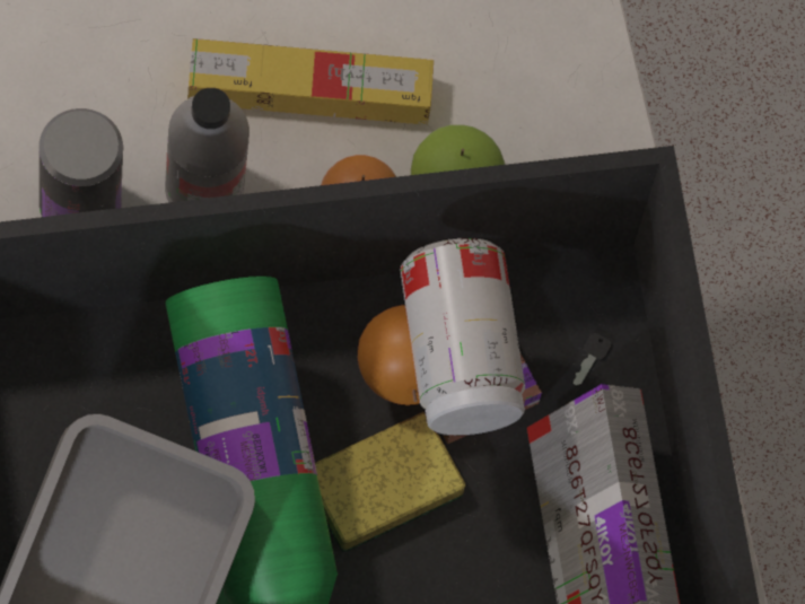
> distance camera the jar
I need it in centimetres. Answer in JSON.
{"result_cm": 353}
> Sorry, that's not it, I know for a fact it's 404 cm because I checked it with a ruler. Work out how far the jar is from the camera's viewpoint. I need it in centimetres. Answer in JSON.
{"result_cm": 404}
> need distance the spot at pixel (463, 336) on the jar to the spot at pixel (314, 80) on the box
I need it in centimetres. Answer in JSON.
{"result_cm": 37}
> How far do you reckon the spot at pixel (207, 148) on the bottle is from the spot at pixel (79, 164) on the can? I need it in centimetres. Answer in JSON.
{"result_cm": 11}
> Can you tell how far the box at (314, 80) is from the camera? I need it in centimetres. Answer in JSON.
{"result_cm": 429}
